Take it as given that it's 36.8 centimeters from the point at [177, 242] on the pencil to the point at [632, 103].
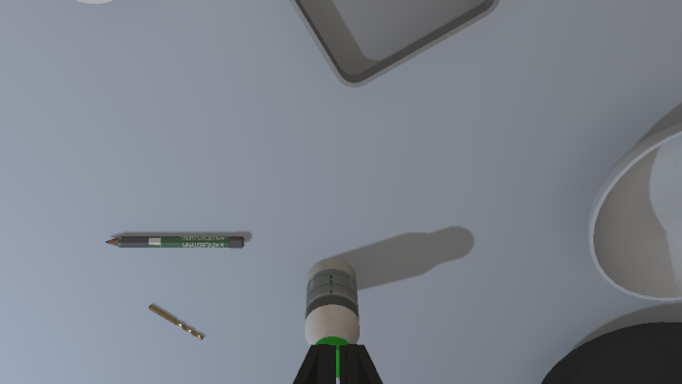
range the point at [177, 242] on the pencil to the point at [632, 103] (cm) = 36.8
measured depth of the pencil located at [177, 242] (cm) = 46.5
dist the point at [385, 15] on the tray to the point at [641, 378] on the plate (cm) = 44.7
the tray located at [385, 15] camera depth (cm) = 38.1
